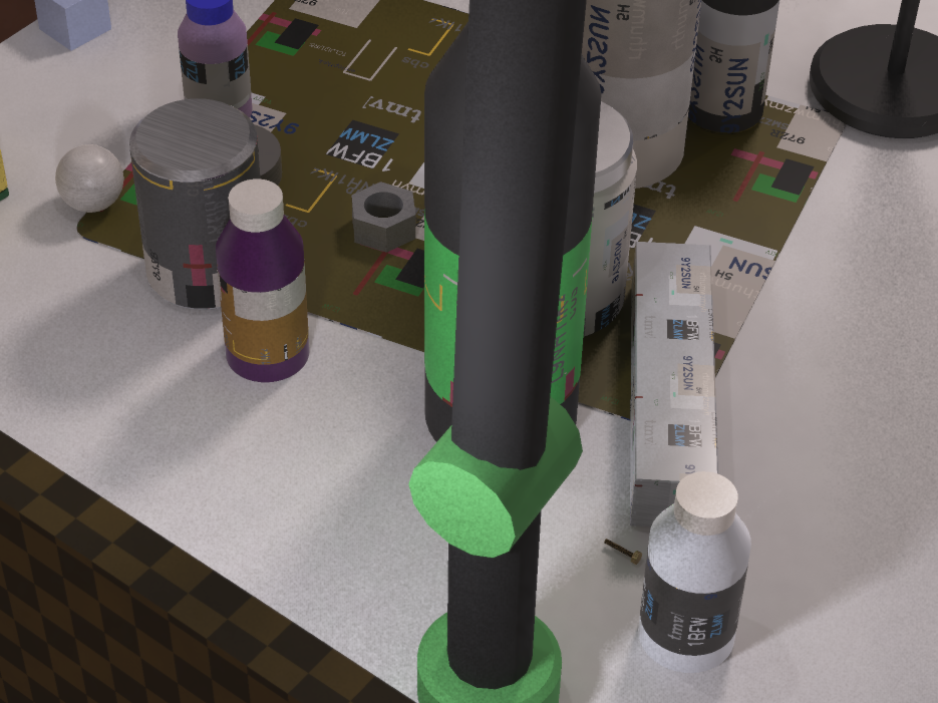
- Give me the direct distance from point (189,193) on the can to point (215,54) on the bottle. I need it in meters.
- 0.178 m
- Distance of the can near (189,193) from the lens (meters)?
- 1.178 m
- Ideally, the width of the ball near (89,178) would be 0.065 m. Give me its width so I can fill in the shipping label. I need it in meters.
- 0.041 m
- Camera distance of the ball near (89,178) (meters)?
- 1.282 m
